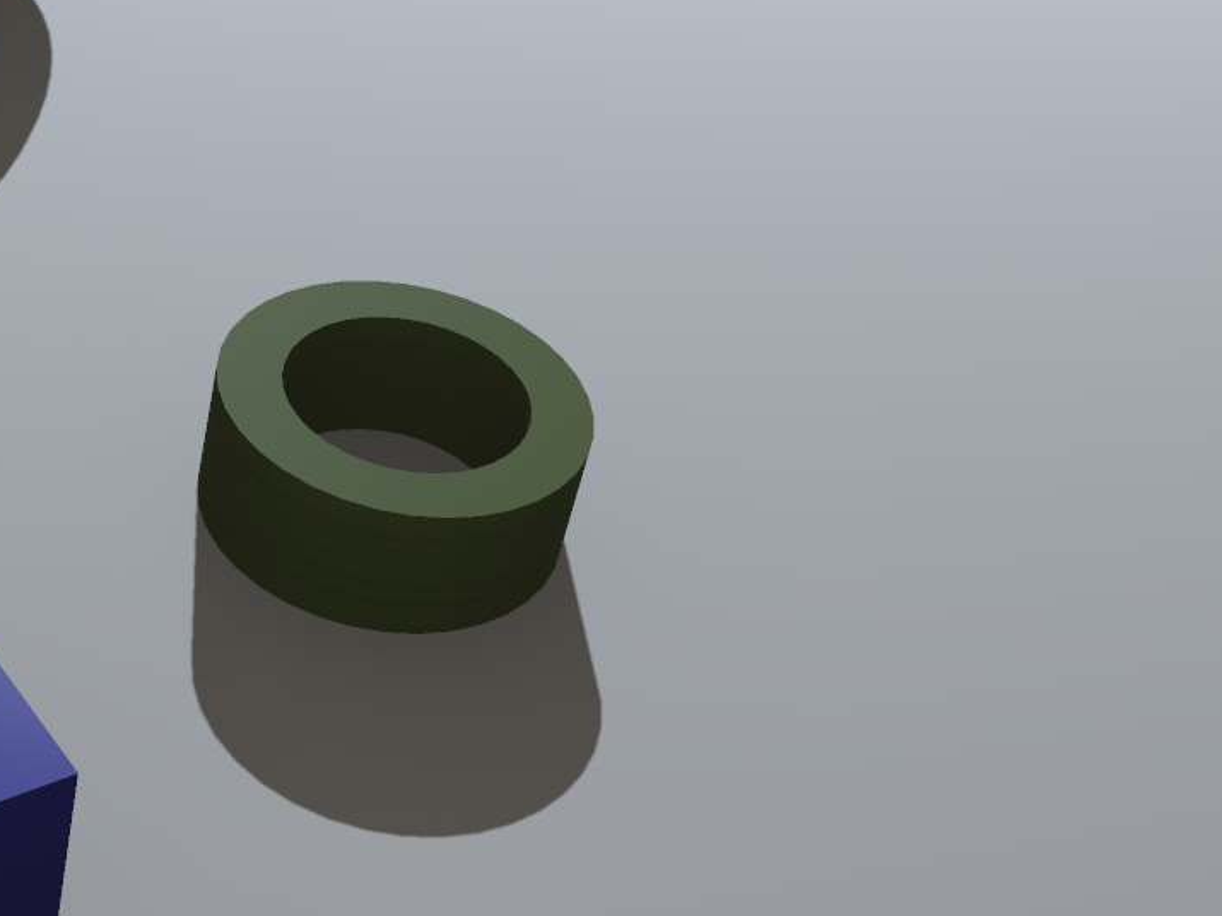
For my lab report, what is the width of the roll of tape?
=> 46 mm.
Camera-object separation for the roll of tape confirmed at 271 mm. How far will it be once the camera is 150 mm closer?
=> 121 mm.
